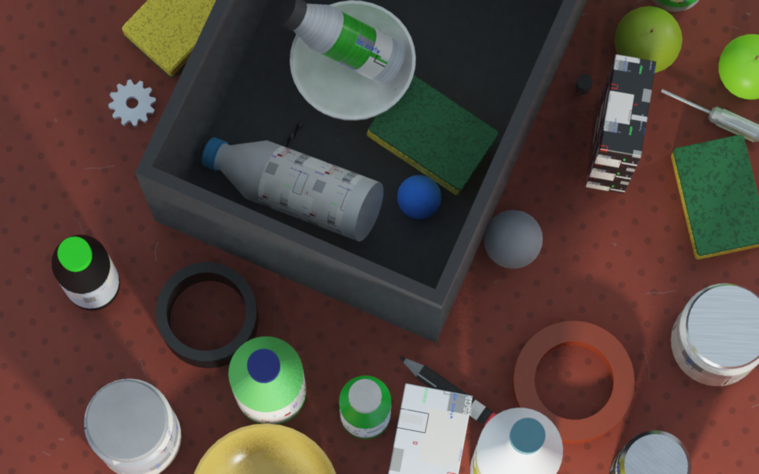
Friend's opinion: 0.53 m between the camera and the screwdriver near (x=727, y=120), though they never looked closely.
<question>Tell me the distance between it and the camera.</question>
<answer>2.58 m</answer>
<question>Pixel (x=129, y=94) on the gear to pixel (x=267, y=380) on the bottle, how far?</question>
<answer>0.38 m</answer>
